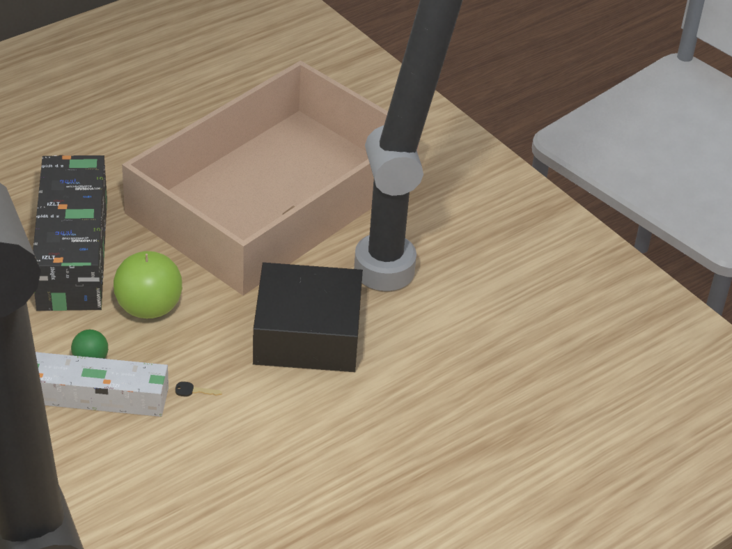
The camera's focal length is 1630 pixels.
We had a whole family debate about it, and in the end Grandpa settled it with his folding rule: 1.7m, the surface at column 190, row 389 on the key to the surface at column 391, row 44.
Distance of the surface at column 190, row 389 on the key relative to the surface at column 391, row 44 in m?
1.7m
